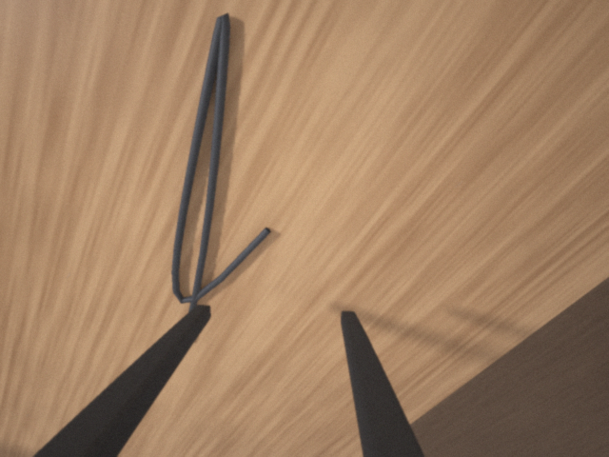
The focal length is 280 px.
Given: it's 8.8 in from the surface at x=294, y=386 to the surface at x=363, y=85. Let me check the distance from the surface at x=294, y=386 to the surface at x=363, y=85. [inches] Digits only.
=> 8.8
